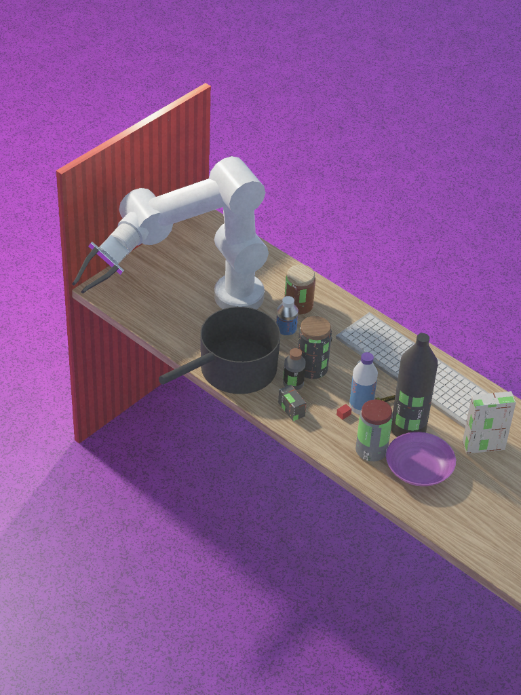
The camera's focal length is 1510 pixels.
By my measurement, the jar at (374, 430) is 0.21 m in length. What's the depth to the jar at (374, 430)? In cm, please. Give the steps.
True span ≈ 21.0 cm (from the question)
Edges: (370, 461), (378, 399)
Span in pixels = √((378 − 370)² + (461 − 399)²) = 63 px
Distance from the camera = focal length × true span / span in pixels = 1510 × 21.0 / 63 = 503.3 cm
